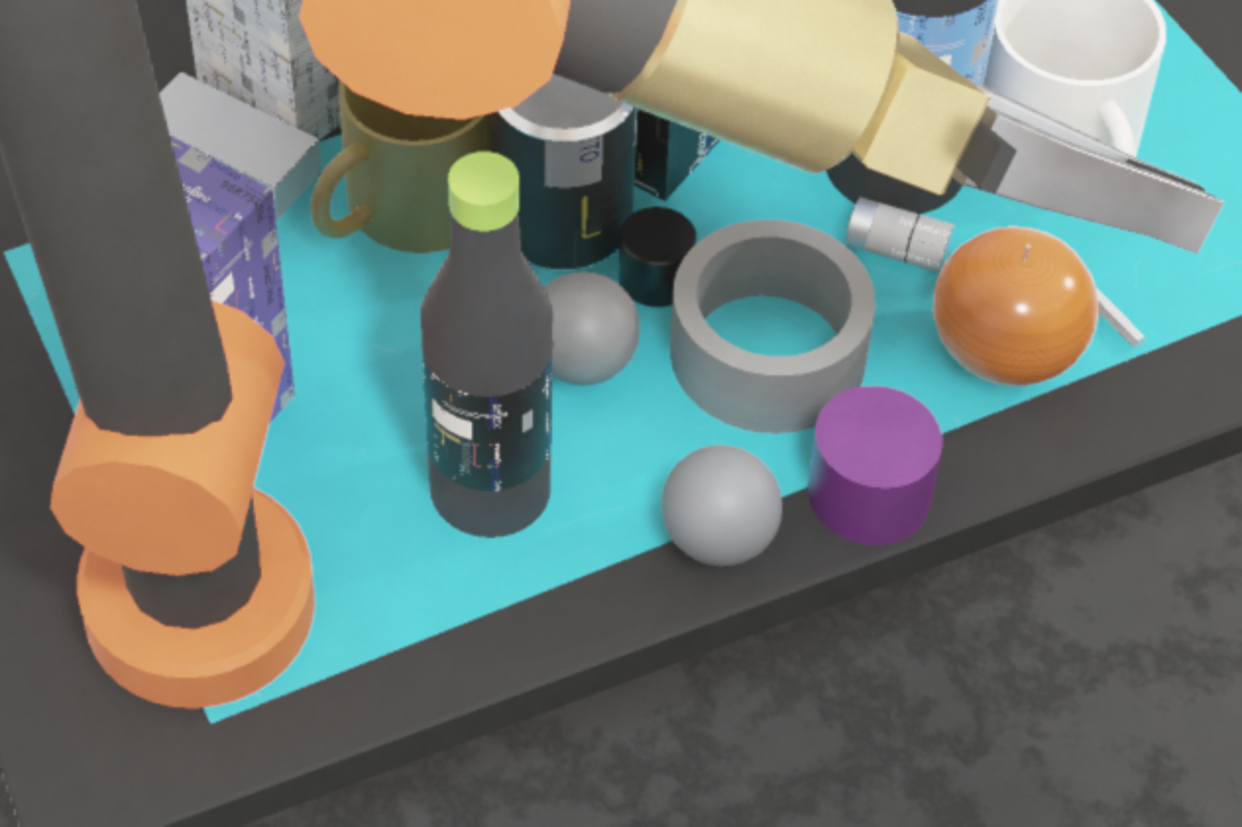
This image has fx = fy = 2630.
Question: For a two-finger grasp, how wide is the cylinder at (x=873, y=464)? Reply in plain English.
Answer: Approximately 0.06 meters.

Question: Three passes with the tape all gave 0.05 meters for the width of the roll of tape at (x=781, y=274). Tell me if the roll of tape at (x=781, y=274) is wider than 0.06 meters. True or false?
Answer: False

